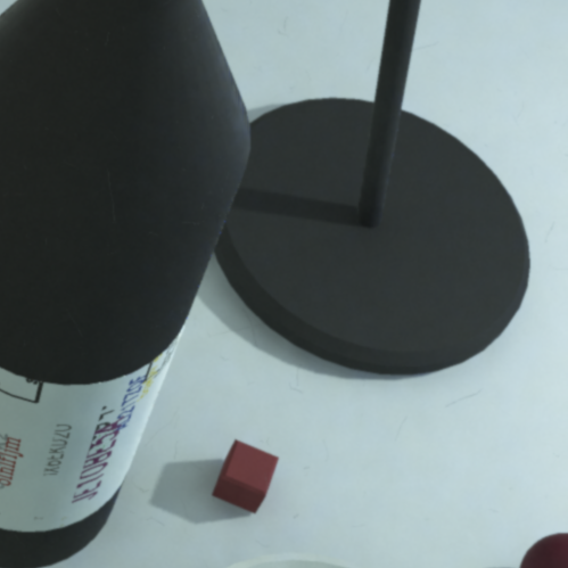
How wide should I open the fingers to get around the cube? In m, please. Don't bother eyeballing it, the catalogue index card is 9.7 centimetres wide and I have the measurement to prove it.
0.021m.
